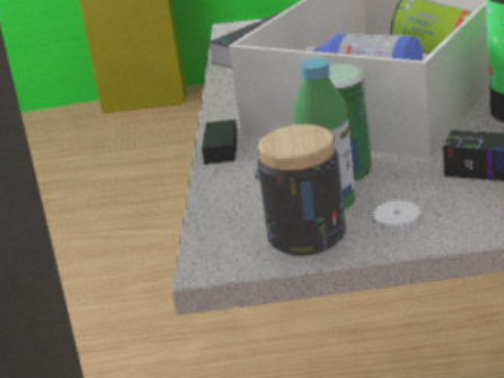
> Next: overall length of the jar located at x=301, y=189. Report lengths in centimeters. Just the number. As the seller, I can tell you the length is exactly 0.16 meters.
16
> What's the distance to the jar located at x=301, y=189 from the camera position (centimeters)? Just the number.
111.7
